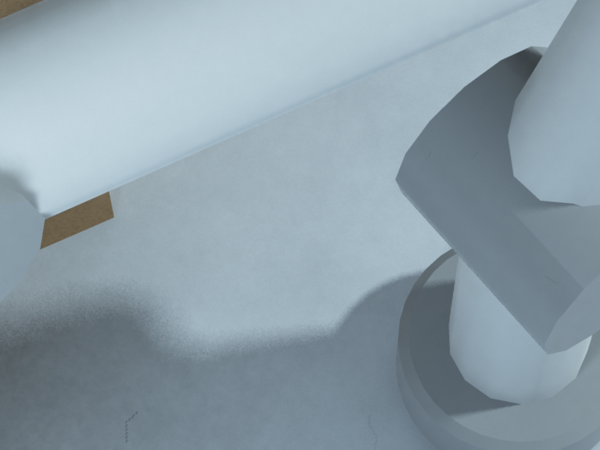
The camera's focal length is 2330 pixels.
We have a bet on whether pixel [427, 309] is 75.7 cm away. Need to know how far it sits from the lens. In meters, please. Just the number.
0.901

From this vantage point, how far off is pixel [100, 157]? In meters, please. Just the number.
0.61

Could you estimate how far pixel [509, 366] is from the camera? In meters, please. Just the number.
0.852

